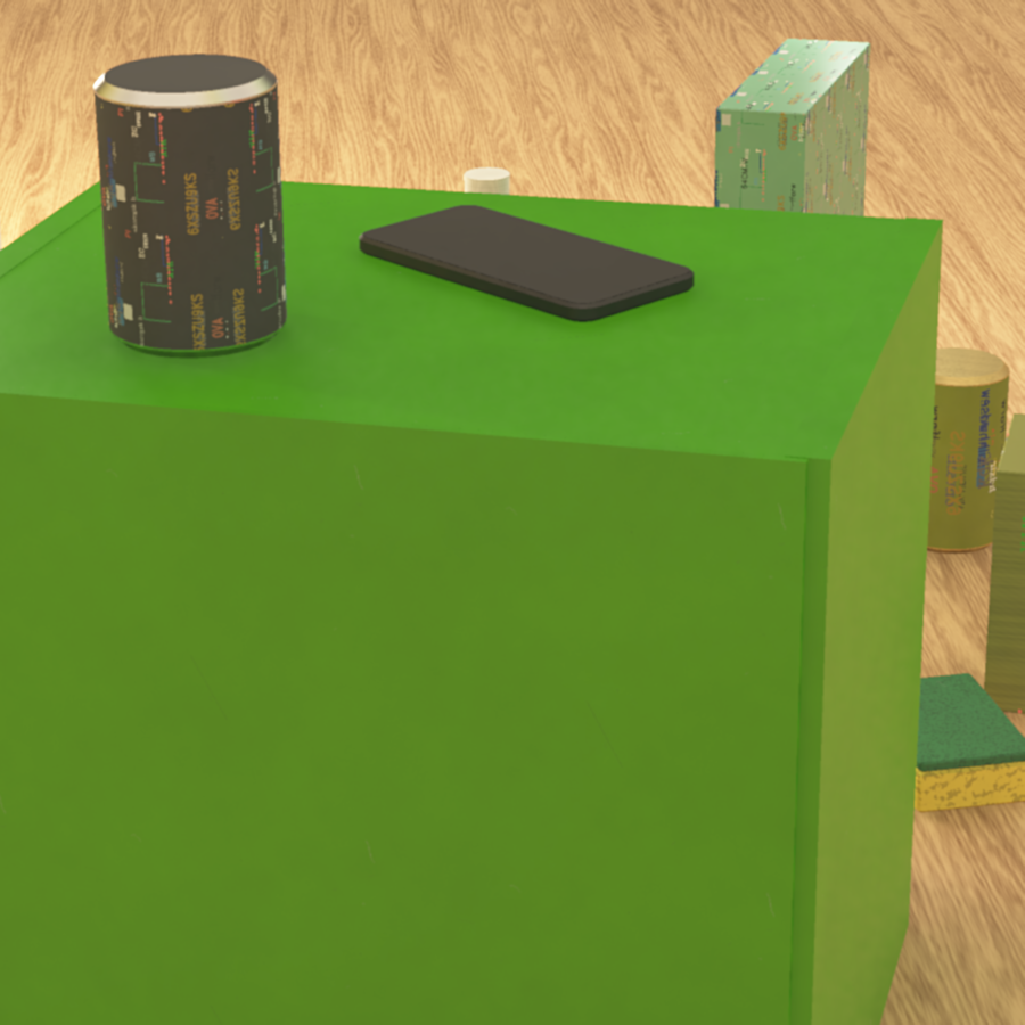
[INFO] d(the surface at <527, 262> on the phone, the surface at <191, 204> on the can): 6.9 in
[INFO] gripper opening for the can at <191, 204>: 2.9 in
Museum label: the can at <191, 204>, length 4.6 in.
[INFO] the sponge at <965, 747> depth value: 58.1 in
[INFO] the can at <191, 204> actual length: 4.6 in
